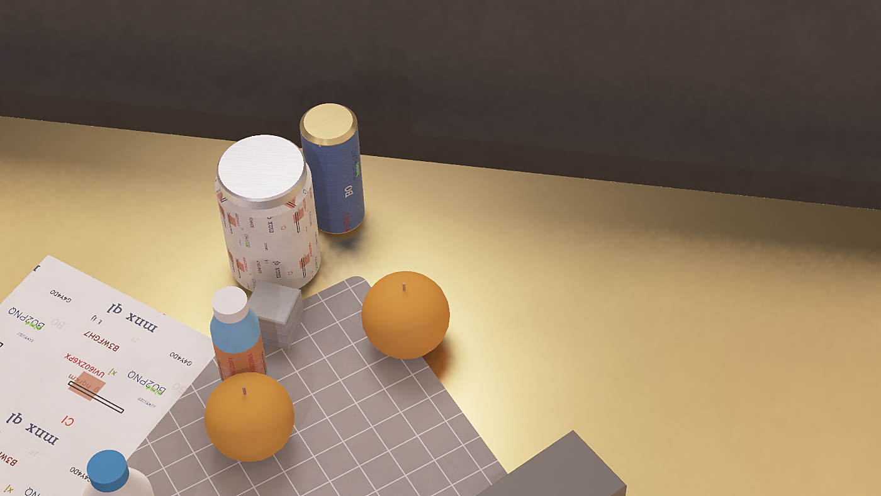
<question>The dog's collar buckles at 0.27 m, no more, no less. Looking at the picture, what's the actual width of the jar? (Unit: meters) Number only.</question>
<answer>0.08</answer>
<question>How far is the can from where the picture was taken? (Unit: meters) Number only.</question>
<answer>1.46</answer>
